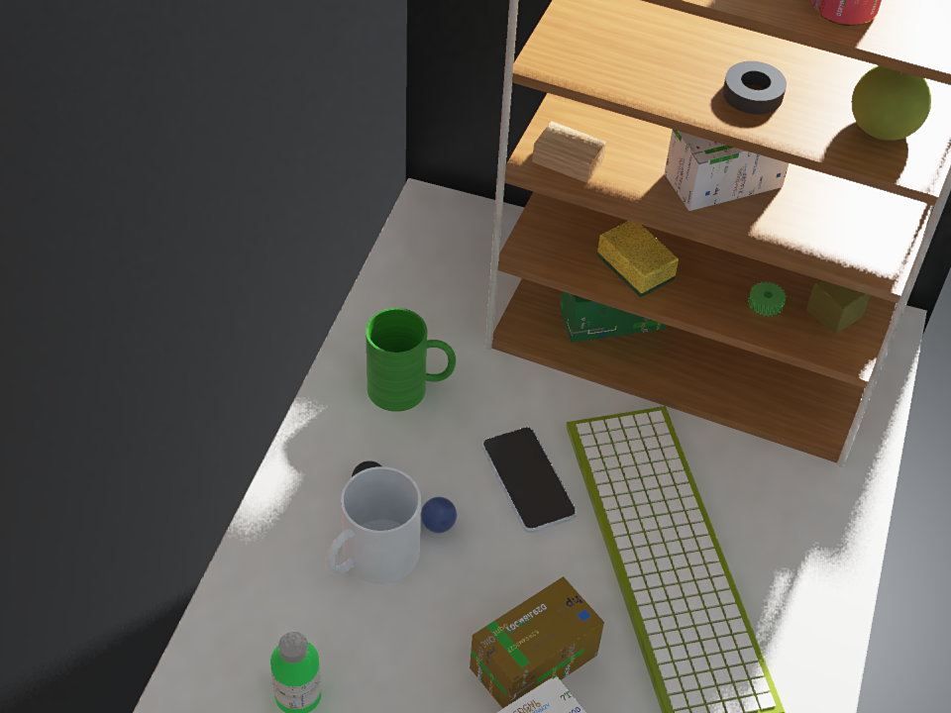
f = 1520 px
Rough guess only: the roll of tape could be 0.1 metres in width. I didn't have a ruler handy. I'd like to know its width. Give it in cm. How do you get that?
Distance ≈ 161.1 cm
Endpoints: (724, 80), (784, 95)
Span in the image = √((784 - 724)² + (95 - 80)²) = 62 px
True span = distance × span in the image / focal length = 161.1 × 62 / 1520 = 6.6 cm
